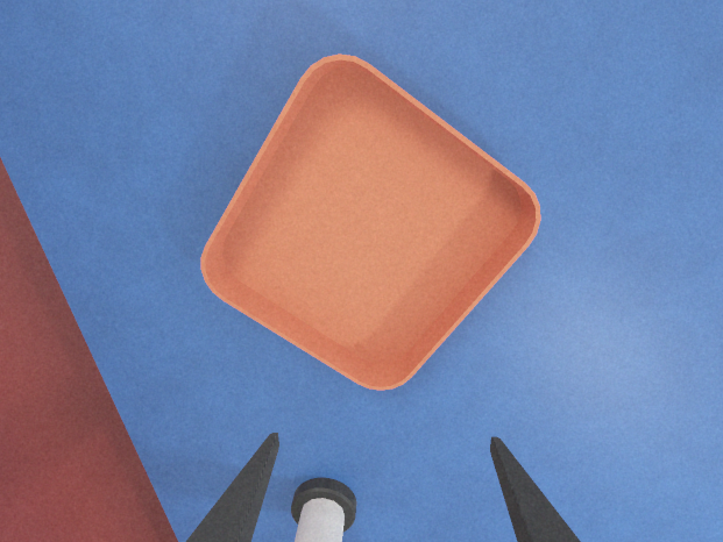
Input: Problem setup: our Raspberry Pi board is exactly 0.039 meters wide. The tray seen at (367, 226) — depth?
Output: 0.429 meters
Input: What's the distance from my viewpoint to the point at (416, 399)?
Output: 0.504 meters
